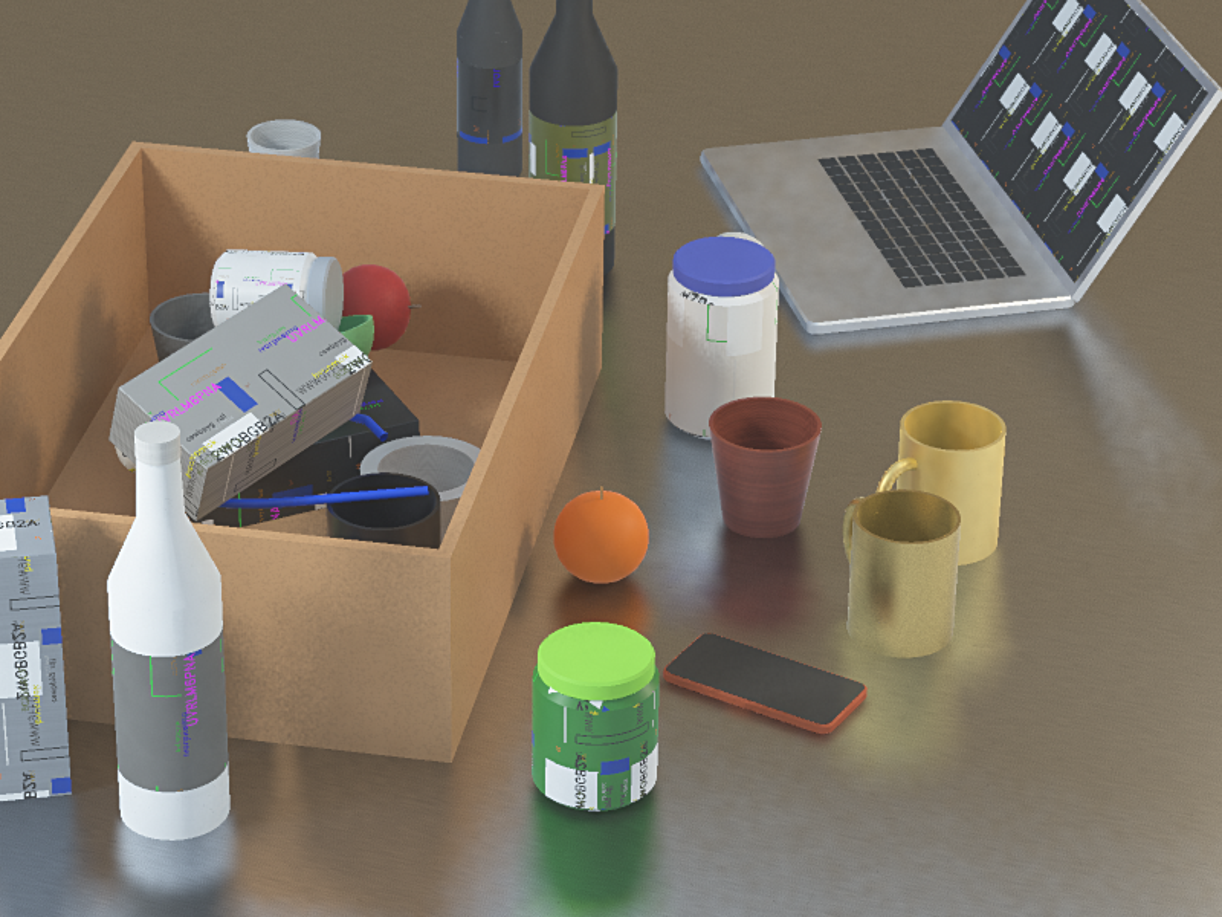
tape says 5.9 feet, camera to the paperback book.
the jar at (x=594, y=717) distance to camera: 8.9 feet
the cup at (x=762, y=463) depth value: 9.9 feet
